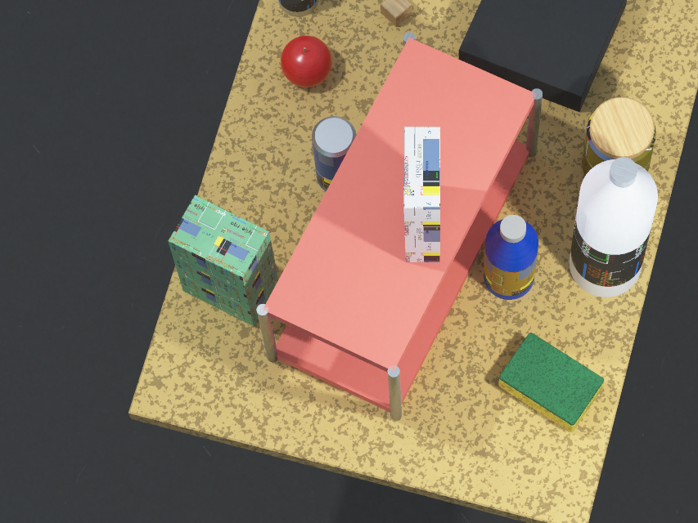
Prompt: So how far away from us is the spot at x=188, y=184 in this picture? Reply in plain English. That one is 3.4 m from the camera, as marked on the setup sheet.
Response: The stated value is 3.4 m.

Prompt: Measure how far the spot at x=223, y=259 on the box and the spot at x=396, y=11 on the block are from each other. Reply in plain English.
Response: It comes to 0.41 m.

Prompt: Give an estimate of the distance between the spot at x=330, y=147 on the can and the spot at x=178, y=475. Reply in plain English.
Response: I get 0.79 m.

